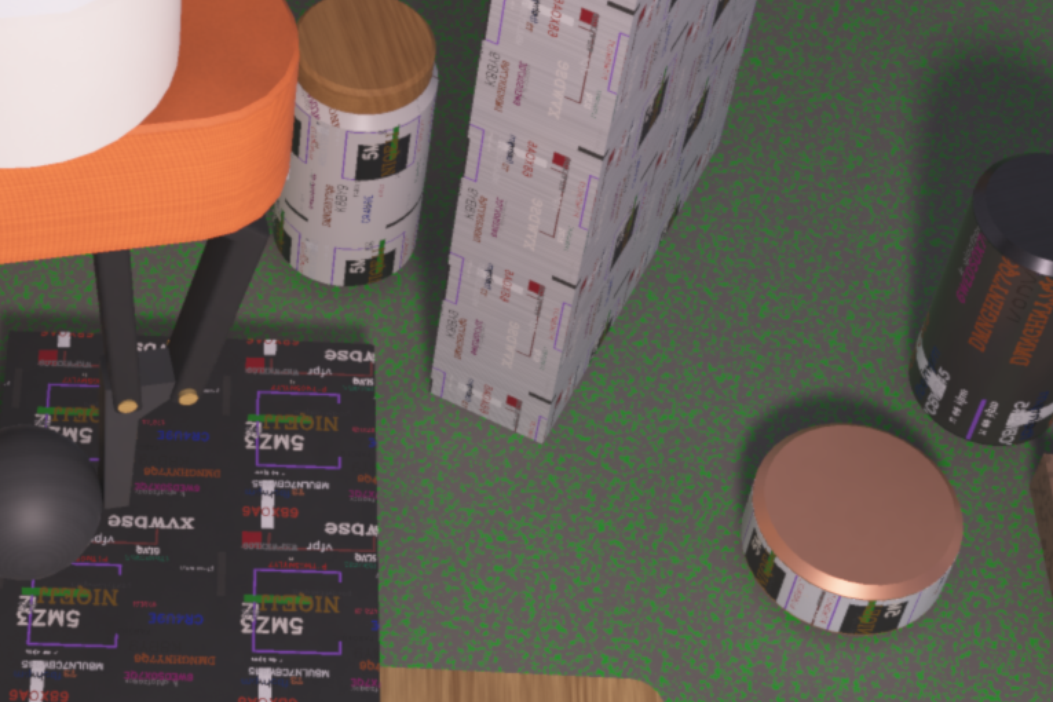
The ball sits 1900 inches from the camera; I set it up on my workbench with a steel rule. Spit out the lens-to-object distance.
Roughly 26.3 inches. The 1900 inches figure must have the wrong number or unit.
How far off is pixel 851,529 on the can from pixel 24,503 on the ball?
19.4 inches
